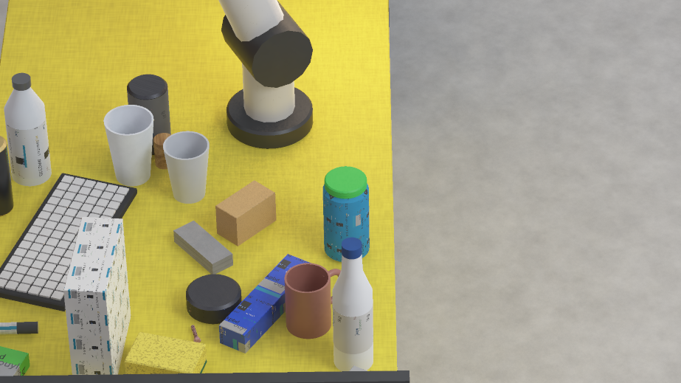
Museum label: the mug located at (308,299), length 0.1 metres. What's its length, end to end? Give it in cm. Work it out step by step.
Real size = 10.0 cm (your figure)
There's nothing to calculate: the length is 10.0 cm.
